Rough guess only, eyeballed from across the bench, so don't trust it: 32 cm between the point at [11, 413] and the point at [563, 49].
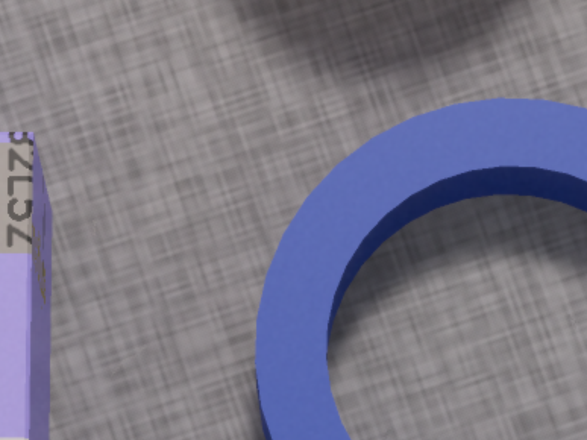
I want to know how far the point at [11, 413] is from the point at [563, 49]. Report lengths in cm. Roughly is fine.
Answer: About 16 cm.
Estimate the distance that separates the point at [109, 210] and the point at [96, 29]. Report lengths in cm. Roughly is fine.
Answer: About 4 cm.
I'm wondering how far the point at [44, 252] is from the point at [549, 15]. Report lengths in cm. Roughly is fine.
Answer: About 12 cm.
